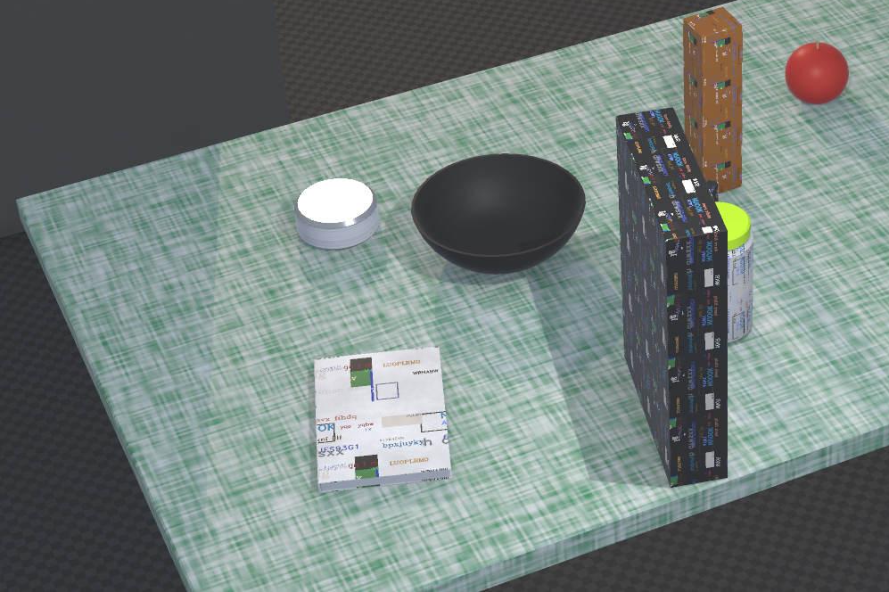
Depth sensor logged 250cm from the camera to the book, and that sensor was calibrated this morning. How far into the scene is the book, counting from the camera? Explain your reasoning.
Distance from the camera: about 250.0 cm (your figure)
Answer: 250.0 cm
